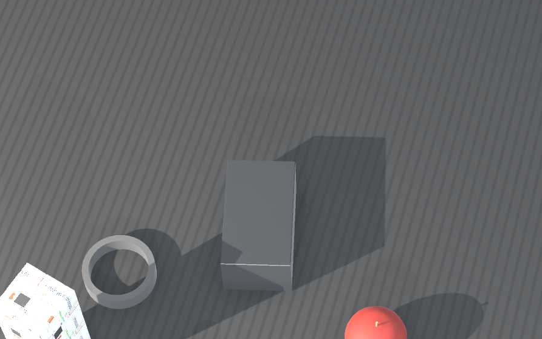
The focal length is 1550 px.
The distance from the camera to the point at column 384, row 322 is 1.9 m.
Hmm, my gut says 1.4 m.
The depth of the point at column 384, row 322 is 1.9 m.
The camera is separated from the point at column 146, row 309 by 2 m.
